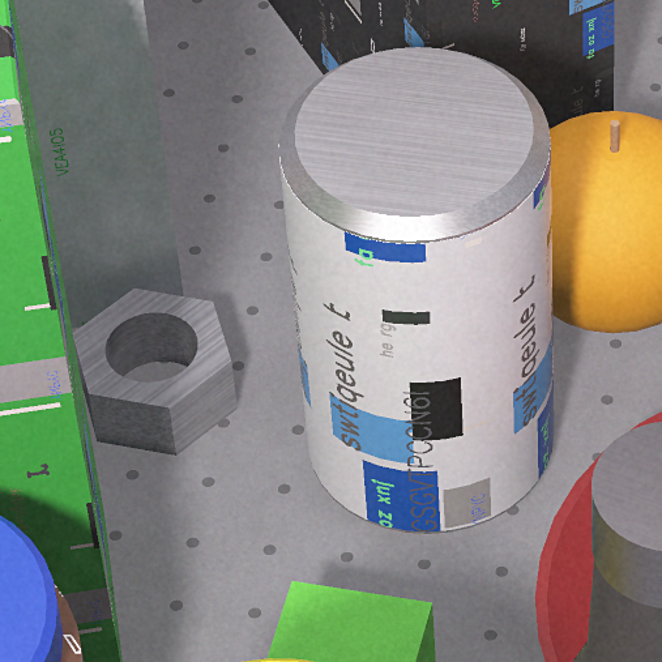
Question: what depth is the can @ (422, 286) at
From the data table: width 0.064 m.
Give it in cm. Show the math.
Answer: True span = 6.4 cm (given)
Edge pixels: (292, 292), (551, 288)
Span in the image = sqrt((551 - 292)^2 + (292 - 288)^2) = 259 px
Focal length ≈ 3260 px
Distance = focal length * true span / span in the image = 3260 * 6.4 / 259 = 80.6 cm
